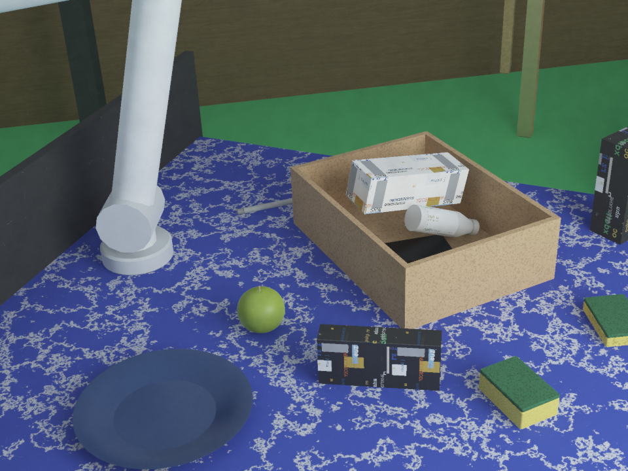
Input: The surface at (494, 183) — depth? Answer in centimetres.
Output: 166 cm
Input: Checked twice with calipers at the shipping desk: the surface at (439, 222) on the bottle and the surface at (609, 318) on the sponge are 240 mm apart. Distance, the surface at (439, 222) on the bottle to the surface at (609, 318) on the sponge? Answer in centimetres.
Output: 24 cm
